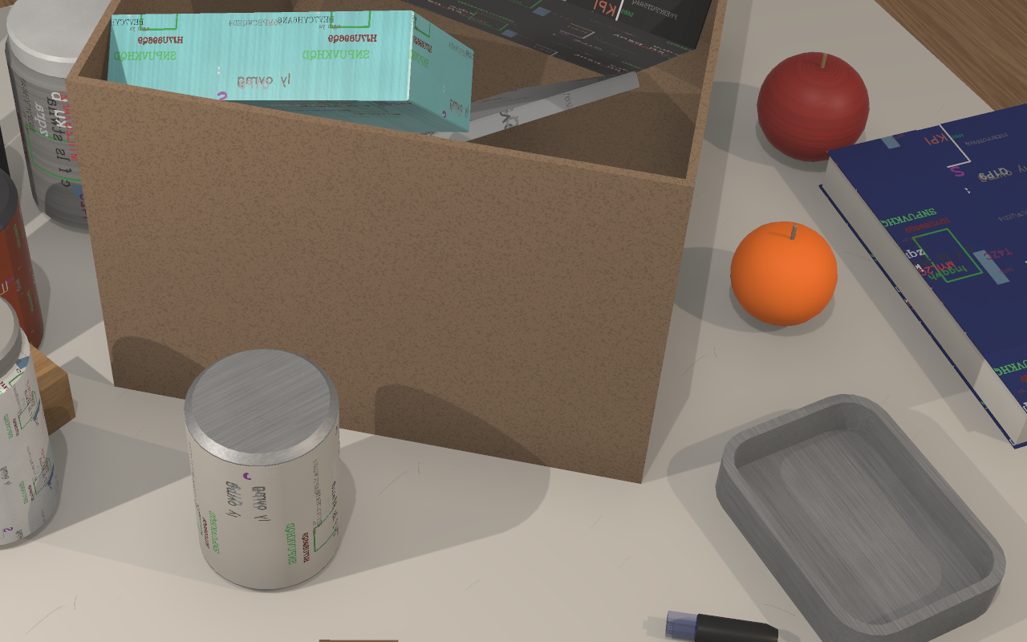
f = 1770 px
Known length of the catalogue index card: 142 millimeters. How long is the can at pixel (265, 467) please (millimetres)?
126 millimeters, roughly.

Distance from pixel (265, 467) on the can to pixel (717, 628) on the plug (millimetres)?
roughly 244 millimeters

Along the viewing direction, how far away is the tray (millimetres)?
It's roughly 954 millimeters from the lens.

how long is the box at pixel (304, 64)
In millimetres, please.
My estimate is 179 millimeters.

